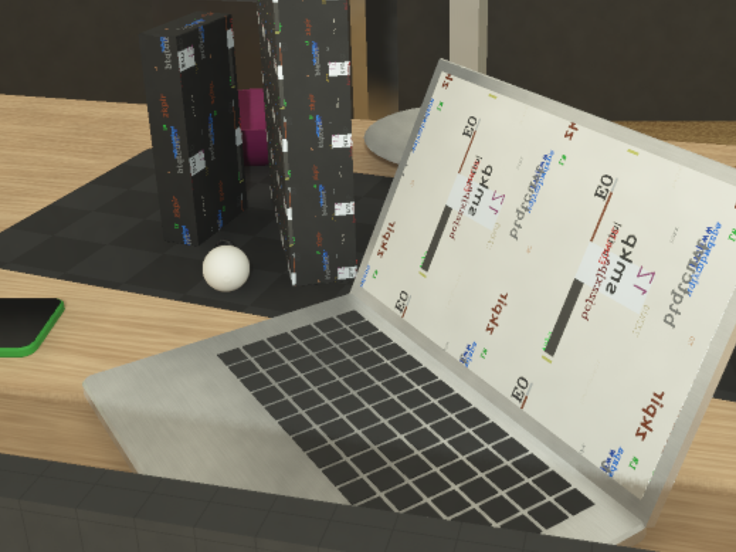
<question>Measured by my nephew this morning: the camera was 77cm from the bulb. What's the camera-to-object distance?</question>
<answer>77cm</answer>
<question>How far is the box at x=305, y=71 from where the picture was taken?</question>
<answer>73cm</answer>
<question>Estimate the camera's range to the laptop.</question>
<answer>64.5cm</answer>
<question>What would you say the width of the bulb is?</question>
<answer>3.7cm</answer>
